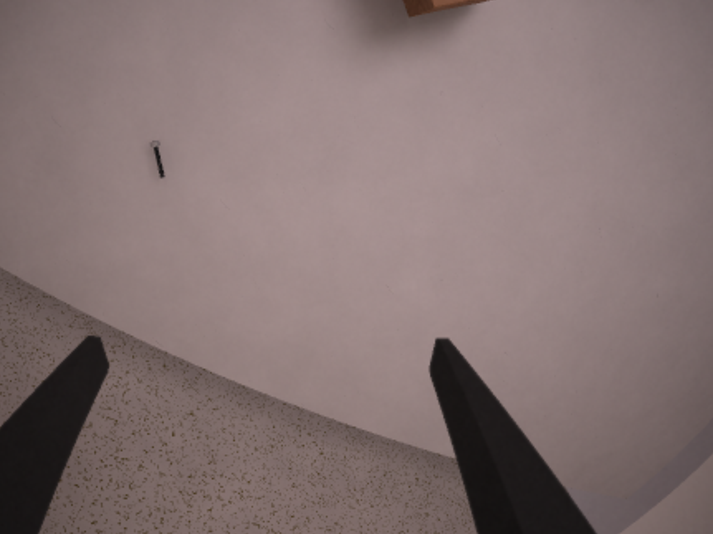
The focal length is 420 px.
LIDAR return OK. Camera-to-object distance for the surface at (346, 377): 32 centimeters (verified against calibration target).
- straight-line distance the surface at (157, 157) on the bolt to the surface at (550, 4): 26 centimeters
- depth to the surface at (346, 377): 32 centimeters
